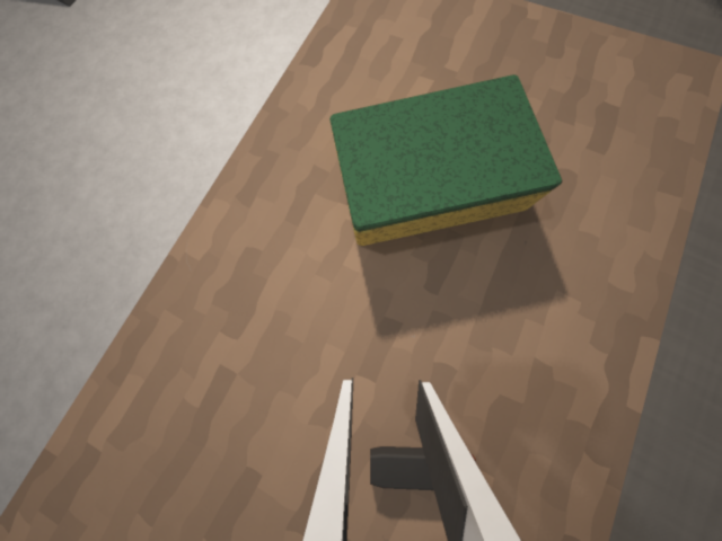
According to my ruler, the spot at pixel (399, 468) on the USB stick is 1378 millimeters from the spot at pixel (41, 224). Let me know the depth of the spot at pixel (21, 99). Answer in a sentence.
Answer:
The camera is 990 millimeters from the spot at pixel (21, 99).
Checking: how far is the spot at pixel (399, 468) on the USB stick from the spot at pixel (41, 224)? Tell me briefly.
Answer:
Straight line: 1378 millimeters.
